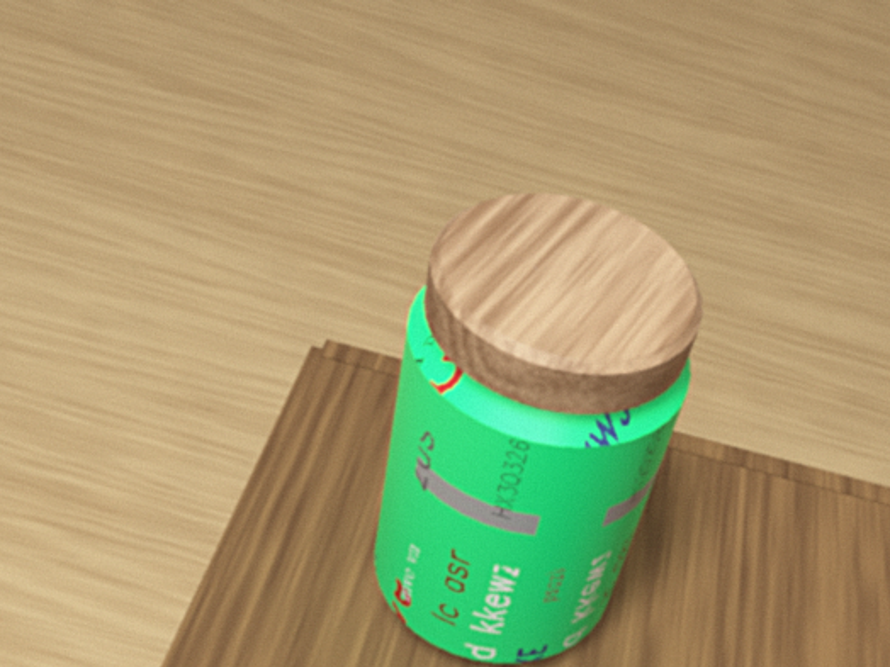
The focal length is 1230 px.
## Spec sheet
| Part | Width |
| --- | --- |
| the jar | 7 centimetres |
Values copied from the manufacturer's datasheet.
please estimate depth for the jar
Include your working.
Actual size ≈ 7.0 cm, as given
Edge pixels: (396, 404), (663, 454)
Size in the image = √((663 - 396)² + (454 - 404)²) = 272 px
Depth = focal length × actual size / size in the image = 1230 × 7.0 / 272 = 31.7 cm
